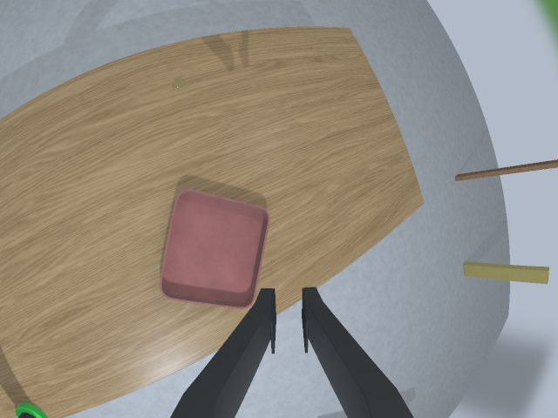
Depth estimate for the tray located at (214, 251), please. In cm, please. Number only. 41.7
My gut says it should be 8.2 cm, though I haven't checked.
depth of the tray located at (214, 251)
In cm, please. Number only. 41.7
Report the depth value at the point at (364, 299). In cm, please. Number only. 157.4
